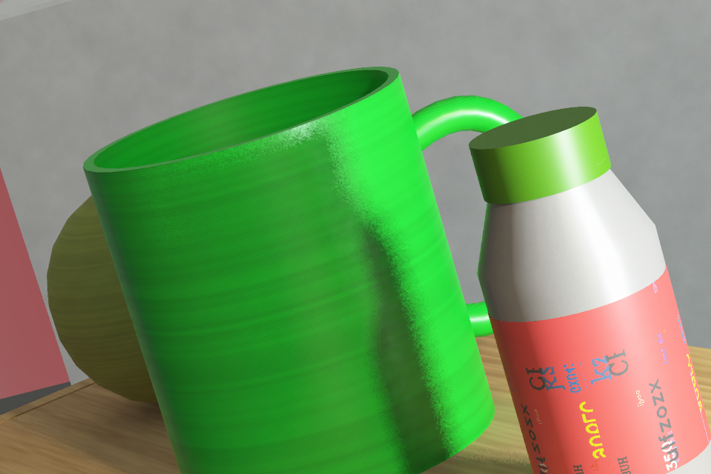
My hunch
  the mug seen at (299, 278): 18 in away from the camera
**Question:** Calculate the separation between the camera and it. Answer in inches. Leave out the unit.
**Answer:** 23.5

